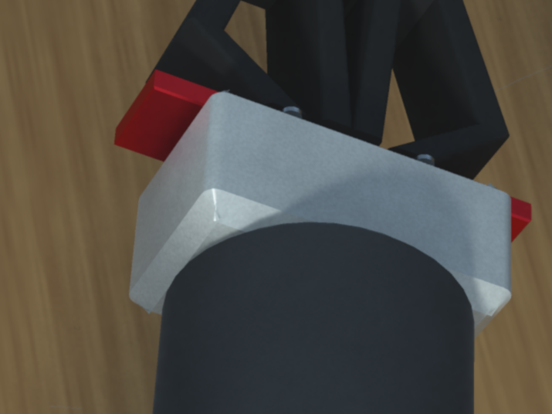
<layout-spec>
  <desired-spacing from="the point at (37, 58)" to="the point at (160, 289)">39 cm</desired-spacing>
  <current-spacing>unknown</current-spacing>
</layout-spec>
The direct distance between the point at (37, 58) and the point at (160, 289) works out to 45.7 cm.
